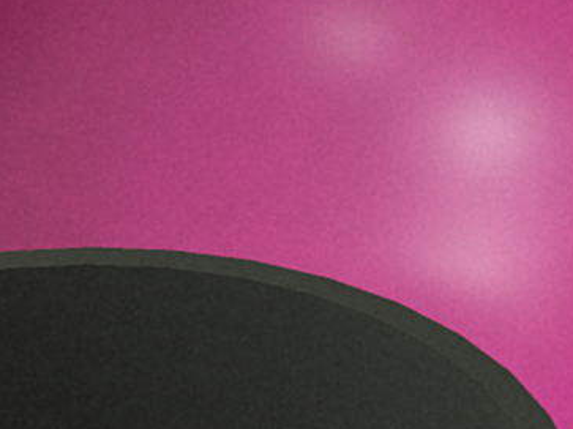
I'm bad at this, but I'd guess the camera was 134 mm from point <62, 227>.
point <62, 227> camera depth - 476 mm
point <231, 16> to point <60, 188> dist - 33 mm
